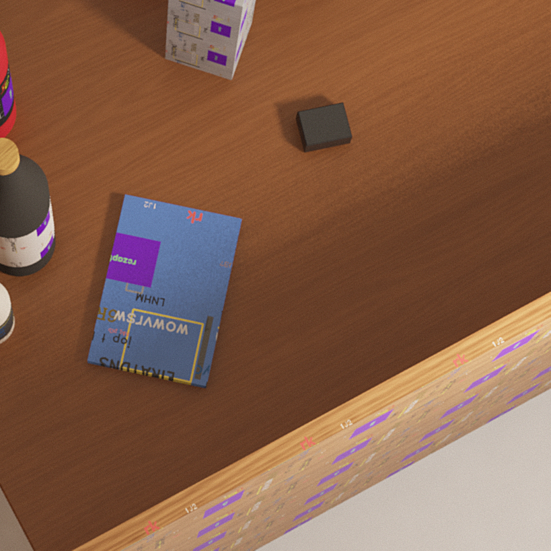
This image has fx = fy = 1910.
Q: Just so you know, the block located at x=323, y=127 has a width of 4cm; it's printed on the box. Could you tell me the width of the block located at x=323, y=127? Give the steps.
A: True size ~ 4.0 cm (given)
There's nothing to calculate: the width is 4.0 cm.
